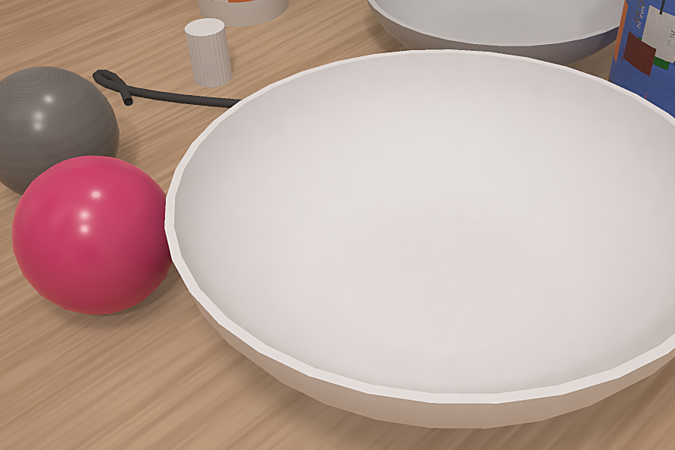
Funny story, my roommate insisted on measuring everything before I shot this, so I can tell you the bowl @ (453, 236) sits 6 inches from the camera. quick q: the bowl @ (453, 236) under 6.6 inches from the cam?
Yes
